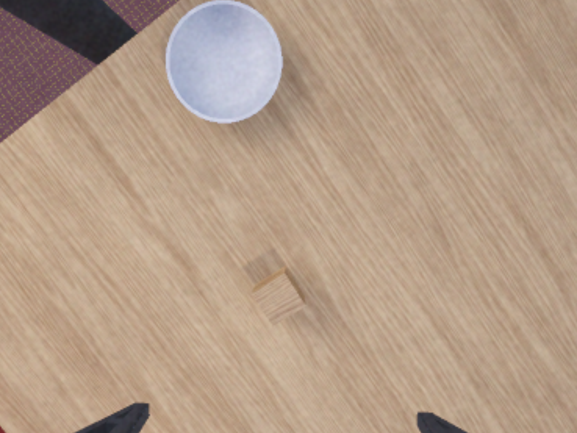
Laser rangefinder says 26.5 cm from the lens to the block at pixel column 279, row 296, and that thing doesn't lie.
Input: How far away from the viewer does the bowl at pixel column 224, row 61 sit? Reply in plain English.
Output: The camera sees the bowl at pixel column 224, row 61 at a depth of 27.6 cm.
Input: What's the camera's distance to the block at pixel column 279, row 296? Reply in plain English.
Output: The block at pixel column 279, row 296 sits 26.5 cm from the camera.
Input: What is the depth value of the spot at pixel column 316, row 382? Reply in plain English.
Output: The camera is separated from the spot at pixel column 316, row 382 by 29.4 cm.
